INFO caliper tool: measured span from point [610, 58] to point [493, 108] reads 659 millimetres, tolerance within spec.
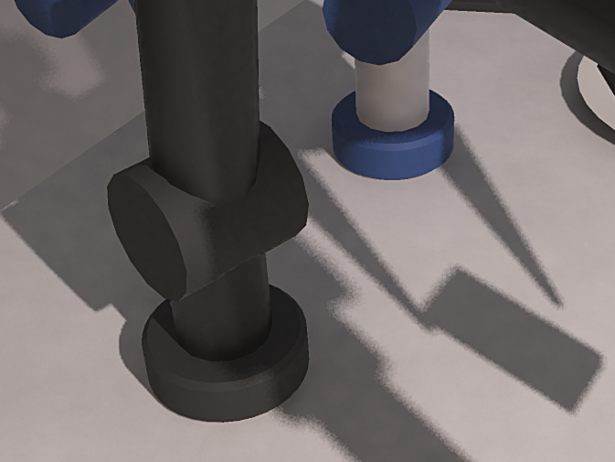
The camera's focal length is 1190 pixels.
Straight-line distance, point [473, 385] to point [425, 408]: 37 millimetres.
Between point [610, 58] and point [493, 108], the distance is 659 millimetres.
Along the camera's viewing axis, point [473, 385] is 762 millimetres out.
